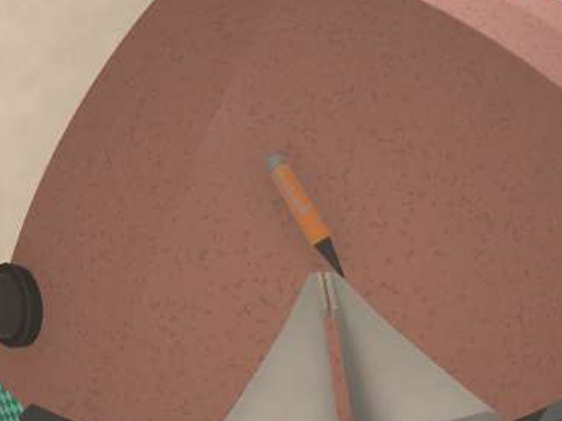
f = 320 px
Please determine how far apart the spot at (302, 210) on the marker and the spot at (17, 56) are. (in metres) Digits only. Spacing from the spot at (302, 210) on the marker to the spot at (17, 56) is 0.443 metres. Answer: 0.443
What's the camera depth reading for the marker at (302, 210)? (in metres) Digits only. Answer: 0.204
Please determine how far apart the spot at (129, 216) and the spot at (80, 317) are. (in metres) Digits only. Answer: 0.094
